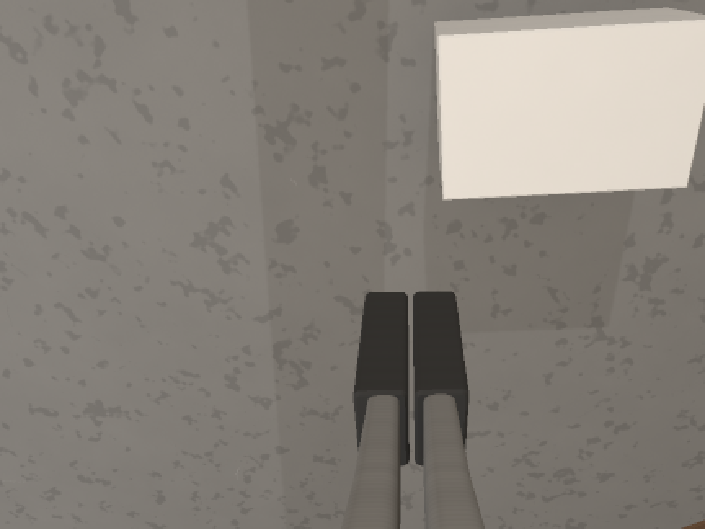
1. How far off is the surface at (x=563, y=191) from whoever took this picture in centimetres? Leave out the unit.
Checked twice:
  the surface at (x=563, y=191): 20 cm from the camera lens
20
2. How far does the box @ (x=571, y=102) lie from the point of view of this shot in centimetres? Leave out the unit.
18.3
